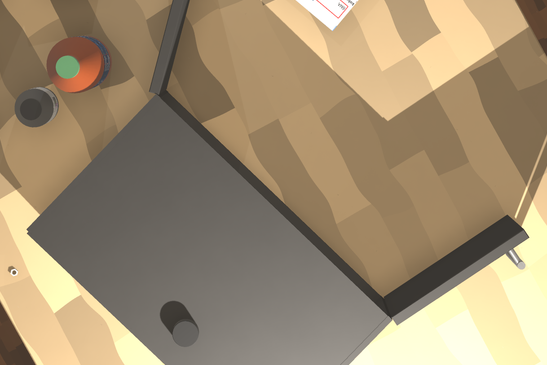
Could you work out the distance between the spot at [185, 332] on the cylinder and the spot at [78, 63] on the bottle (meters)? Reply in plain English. Straight-line distance, the spot at [185, 332] on the cylinder to the spot at [78, 63] on the bottle: 0.39 meters.
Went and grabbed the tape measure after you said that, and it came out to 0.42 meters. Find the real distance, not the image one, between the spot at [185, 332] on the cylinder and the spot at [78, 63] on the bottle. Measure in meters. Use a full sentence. The 3D distance between the spot at [185, 332] on the cylinder and the spot at [78, 63] on the bottle comes to 0.42 meters.
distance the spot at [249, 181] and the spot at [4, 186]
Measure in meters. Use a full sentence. The Euclidean distance from the spot at [249, 181] to the spot at [4, 186] measures 0.38 meters.
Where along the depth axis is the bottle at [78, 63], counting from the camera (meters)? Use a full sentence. The distance from the camera to the bottle at [78, 63] is 3.41 meters.
